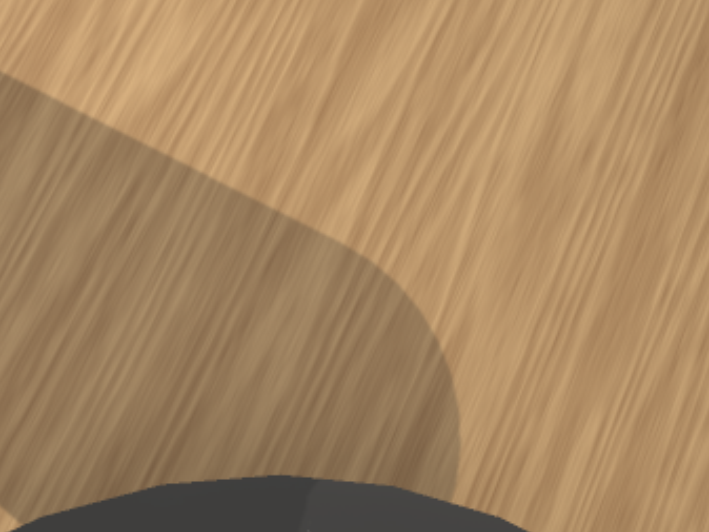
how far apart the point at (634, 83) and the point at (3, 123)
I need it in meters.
0.135
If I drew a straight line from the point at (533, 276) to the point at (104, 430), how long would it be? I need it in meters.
0.093
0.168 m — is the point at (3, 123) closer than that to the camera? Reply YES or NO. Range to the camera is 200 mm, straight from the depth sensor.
NO
